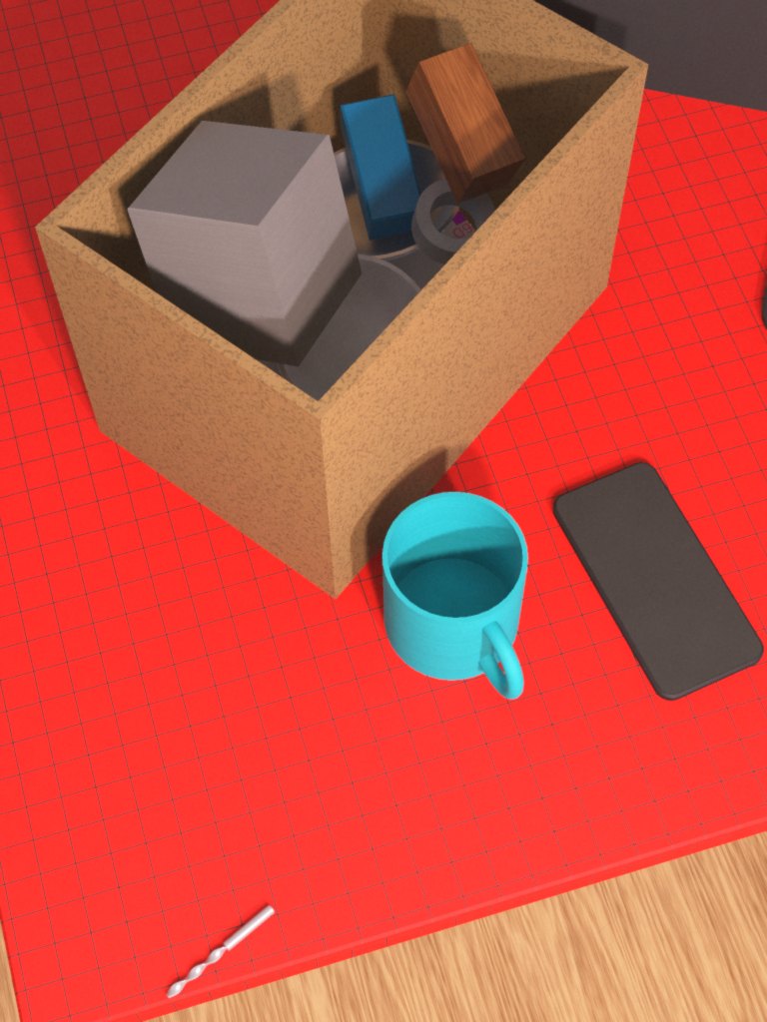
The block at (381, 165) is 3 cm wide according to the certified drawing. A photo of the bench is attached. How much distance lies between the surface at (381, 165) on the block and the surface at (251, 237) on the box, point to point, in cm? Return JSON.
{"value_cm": 15}
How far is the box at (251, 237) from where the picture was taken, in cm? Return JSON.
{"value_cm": 71}
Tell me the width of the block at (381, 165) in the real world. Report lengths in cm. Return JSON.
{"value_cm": 3}
